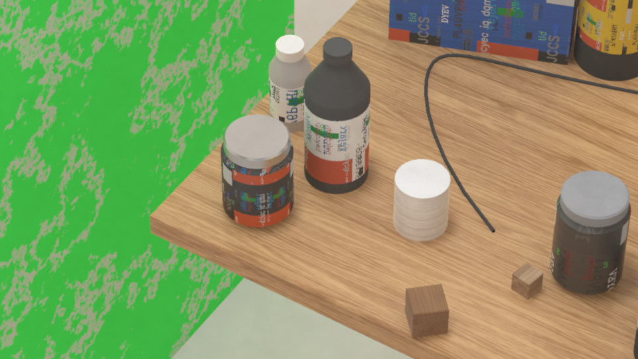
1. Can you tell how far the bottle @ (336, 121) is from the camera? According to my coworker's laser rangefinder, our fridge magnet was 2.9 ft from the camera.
7.8 ft
